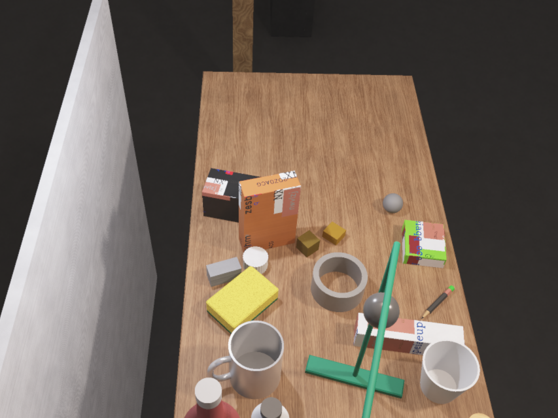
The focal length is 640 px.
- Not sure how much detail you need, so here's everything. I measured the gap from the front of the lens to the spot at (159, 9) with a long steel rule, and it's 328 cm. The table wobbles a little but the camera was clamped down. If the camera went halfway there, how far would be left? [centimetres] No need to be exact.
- 164 cm
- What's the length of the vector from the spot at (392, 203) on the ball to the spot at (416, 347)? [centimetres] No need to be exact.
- 31 cm
